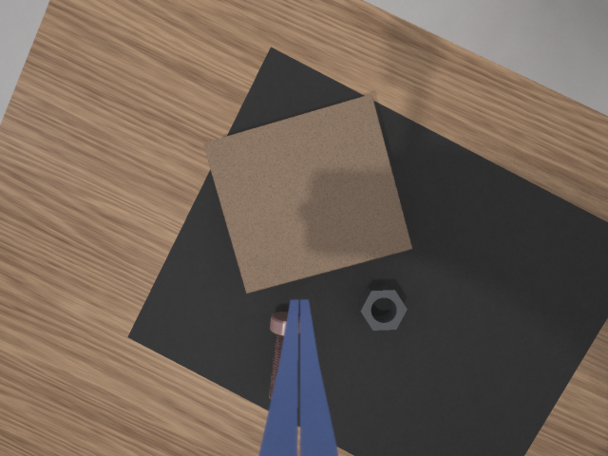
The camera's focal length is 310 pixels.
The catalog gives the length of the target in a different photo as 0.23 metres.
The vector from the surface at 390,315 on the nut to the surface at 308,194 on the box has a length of 0.15 metres.
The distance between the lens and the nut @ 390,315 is 0.3 metres.
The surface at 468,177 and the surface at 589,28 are 1.26 metres apart.
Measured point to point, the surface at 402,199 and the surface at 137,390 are 0.34 metres apart.
